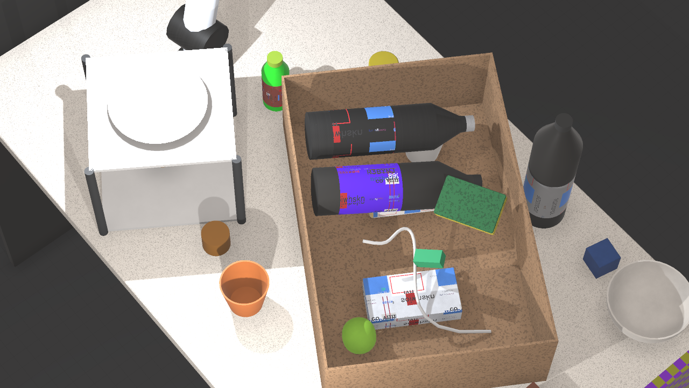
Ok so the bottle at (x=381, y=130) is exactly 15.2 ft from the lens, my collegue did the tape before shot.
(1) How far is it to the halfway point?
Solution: 7.6 ft
